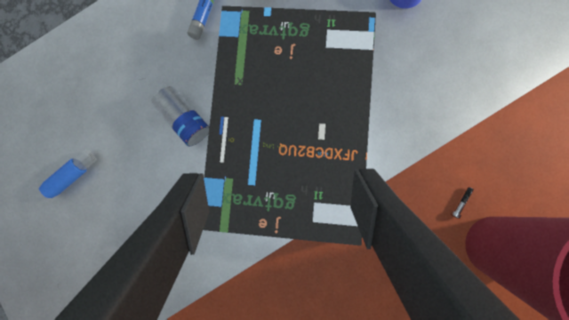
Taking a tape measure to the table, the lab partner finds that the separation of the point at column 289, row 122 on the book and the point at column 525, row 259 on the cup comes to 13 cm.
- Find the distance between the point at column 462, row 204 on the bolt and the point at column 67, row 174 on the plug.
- about 26 cm
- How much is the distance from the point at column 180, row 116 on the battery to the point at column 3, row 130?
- about 14.3 cm
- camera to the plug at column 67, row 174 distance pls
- about 18.9 cm
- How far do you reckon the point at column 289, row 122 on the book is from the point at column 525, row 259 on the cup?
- 13 cm
